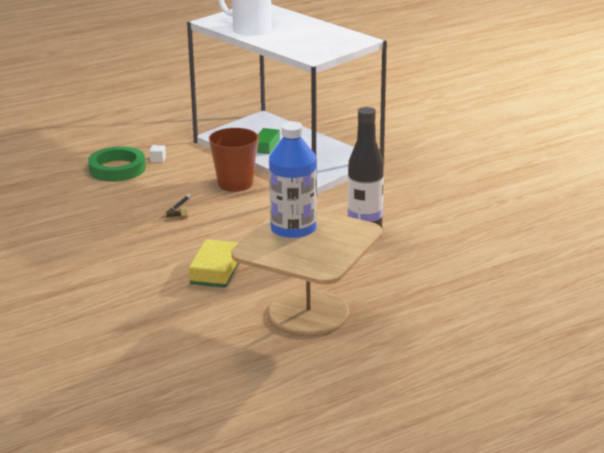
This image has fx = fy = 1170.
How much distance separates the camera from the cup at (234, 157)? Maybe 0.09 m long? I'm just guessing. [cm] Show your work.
Physical size ≈ 12.3 cm
Edges: (233, 127), (233, 191)
Size in the image = 191 - 127 = 64 px
Distance from the camera = focal length × physical size / size in the image = 1170 × 12.3 / 64 = 224.9 cm
